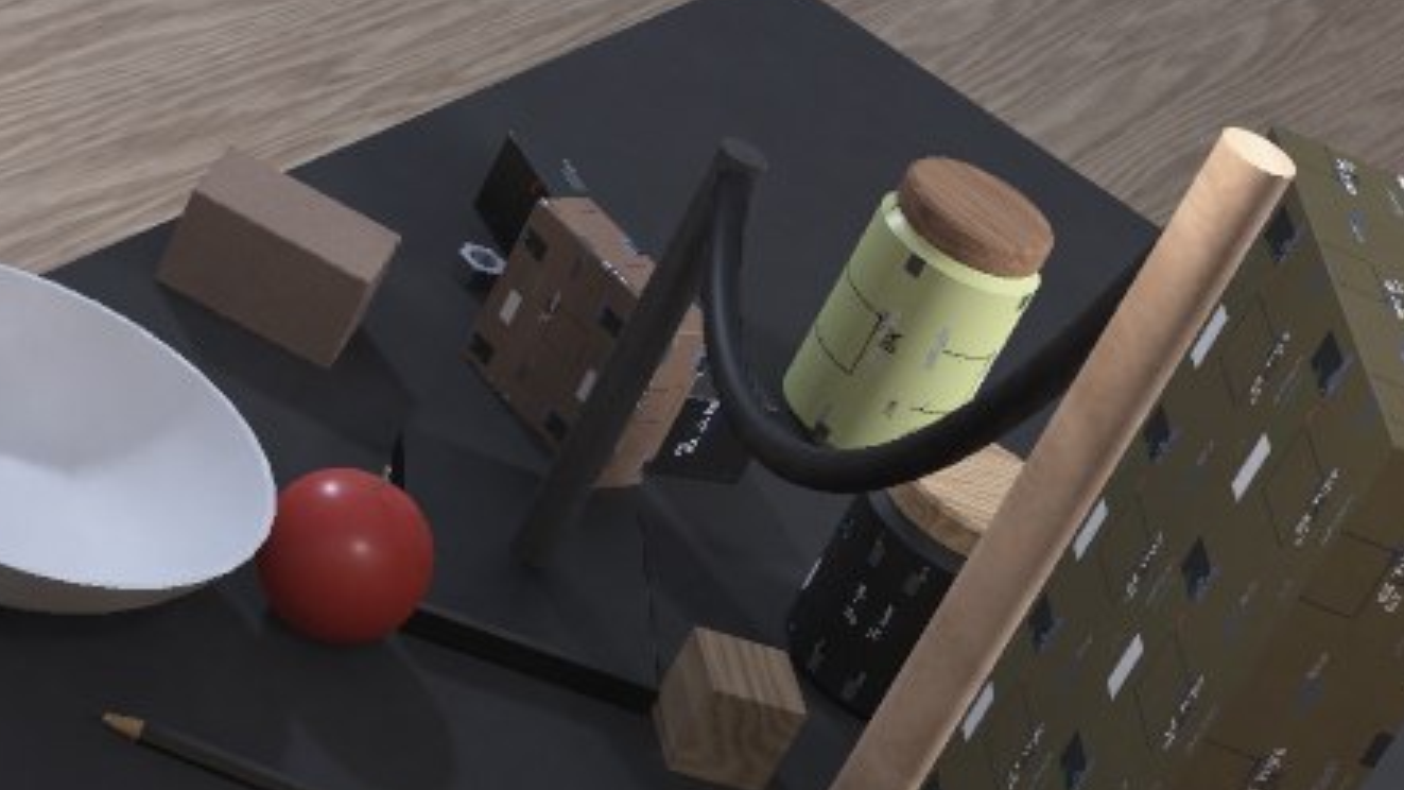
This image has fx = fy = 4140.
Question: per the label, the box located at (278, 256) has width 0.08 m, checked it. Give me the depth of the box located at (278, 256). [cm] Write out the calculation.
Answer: Physical size = 8.0 cm (as stated)
Opposite edges: (187, 209), (367, 305)
Size in the image = √((367 − 187)² + (305 − 209)²) = 204 px
Depth = focal length × physical size ÷ size in the image = 4140 × 8.0 ÷ 204 = 162.4 cm
